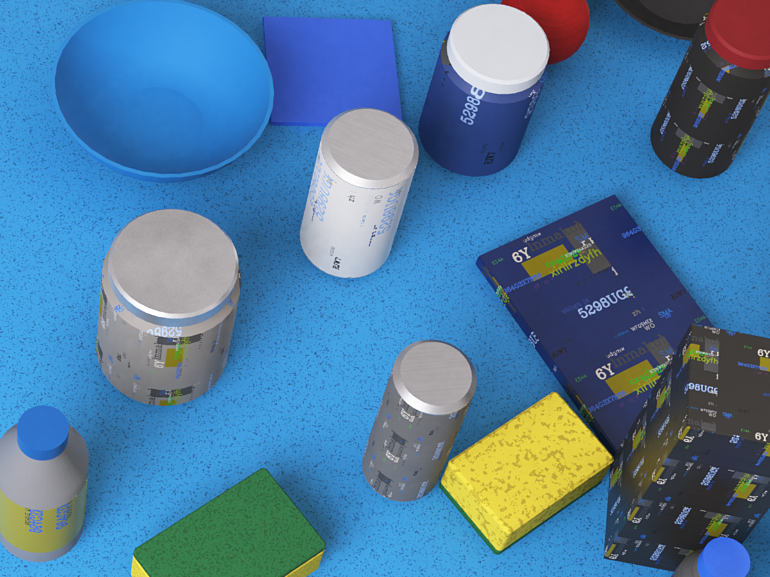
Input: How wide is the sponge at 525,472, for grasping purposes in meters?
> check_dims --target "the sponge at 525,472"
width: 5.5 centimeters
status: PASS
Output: 0.055 meters.
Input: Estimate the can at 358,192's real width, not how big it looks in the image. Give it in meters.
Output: ~0.051 meters.
